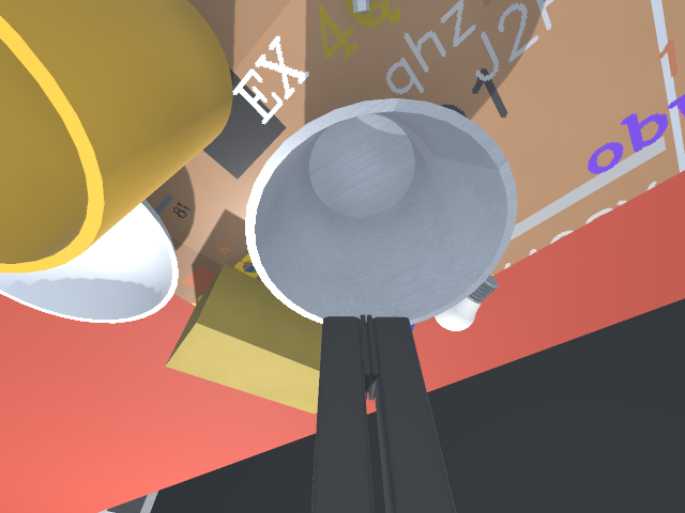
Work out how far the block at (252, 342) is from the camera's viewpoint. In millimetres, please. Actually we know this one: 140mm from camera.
140
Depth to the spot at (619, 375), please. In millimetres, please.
321
